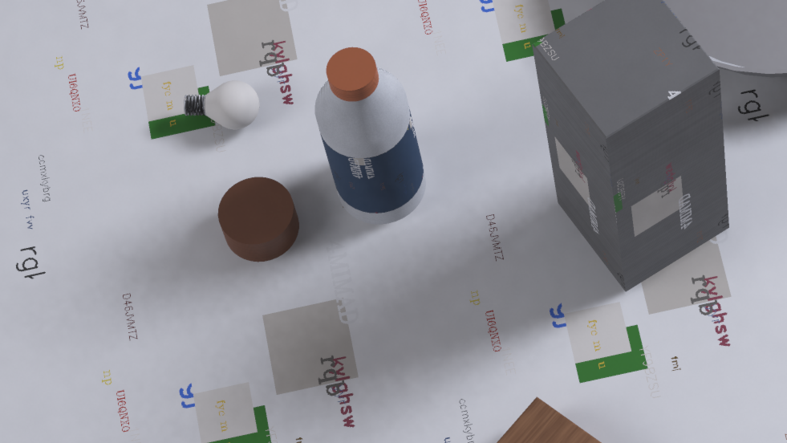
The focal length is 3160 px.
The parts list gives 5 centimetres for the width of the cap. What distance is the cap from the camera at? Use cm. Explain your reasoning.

Actual size ≈ 5.0 cm (your figure)
Edges: (223, 231), (294, 207)
Apparent size = √((294 − 223)² + (231 − 207)²) = 75 px
Distance = focal length × actual size ÷ apparent size = 3160 × 5.0 ÷ 75 = 210.7 cm
